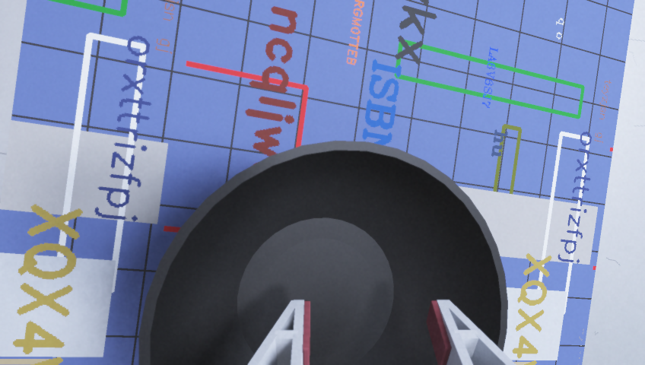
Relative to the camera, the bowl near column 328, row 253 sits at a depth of 16 centimeters.
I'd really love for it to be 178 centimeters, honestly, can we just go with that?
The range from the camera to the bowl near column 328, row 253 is 16 centimeters.
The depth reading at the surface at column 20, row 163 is 13 centimeters.
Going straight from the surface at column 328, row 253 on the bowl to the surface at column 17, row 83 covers 13 centimeters.
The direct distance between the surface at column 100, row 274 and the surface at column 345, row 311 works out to 10 centimeters.
